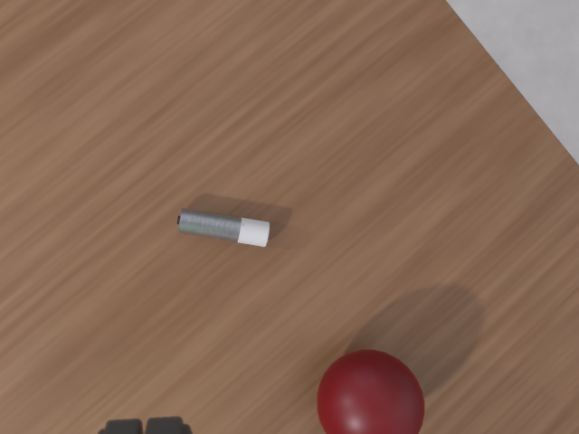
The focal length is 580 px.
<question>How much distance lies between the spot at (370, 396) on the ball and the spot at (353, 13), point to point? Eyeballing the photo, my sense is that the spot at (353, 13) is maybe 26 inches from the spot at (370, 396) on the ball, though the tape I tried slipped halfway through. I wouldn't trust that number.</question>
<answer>about 9 inches</answer>
